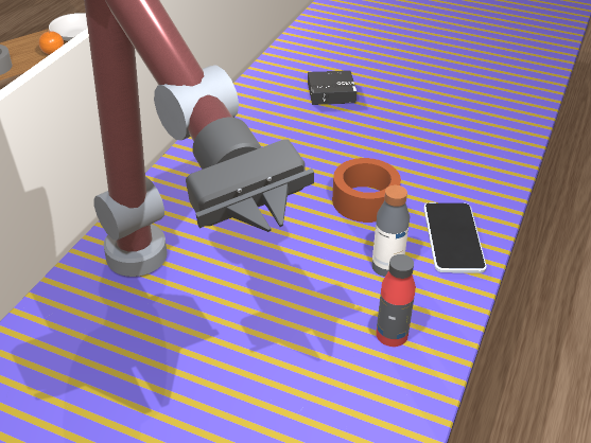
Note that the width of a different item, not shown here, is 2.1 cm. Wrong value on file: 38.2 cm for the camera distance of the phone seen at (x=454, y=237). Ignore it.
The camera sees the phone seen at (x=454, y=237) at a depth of 120.1 cm.
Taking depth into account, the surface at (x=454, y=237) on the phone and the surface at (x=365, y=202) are 14.5 cm apart.
